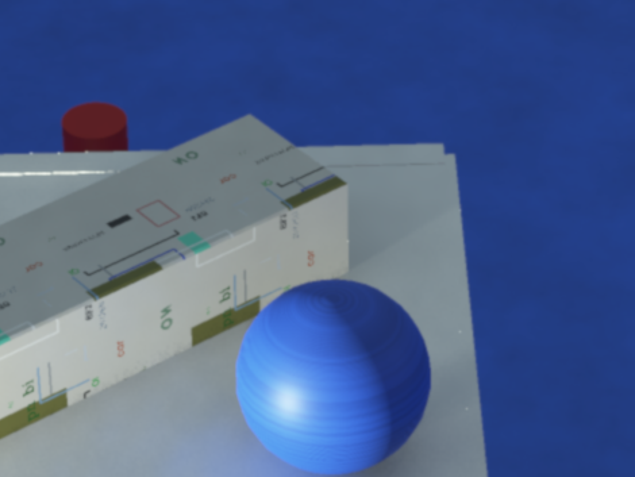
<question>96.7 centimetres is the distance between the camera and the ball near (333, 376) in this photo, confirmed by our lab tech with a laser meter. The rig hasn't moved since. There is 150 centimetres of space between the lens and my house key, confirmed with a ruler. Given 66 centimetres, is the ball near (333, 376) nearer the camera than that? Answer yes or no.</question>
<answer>No</answer>
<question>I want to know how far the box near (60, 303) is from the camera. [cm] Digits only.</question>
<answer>101.4</answer>
